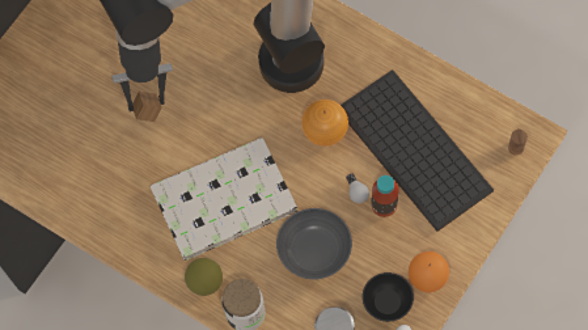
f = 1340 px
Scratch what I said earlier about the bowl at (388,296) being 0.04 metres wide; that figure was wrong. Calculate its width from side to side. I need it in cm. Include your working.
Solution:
Distance from the camera ≈ 235.1 cm
Edges: (363, 297), (413, 297)
Size in the image = 413 − 363 = 50 px
Real size = distance from the camera × size in the image / focal length = 235.1 × 50 / 1340 = 8.8 cm
